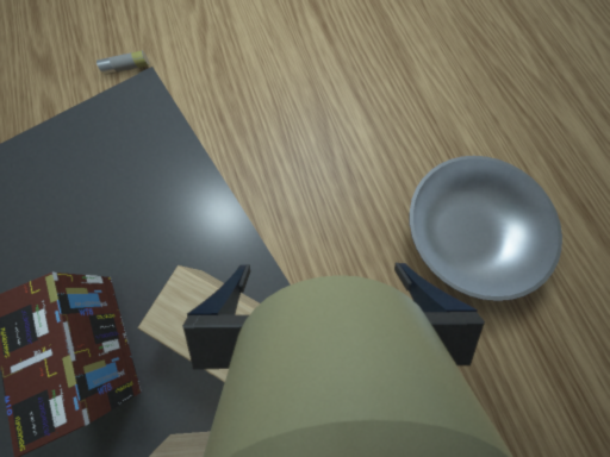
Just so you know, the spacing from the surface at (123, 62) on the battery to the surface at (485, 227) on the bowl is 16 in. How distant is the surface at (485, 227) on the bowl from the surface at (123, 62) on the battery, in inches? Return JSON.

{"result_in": 16}

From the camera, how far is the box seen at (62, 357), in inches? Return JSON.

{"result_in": 6.7}

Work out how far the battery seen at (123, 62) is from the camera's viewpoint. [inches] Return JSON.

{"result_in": 11.2}

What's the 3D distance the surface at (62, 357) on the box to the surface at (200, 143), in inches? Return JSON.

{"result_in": 8.1}

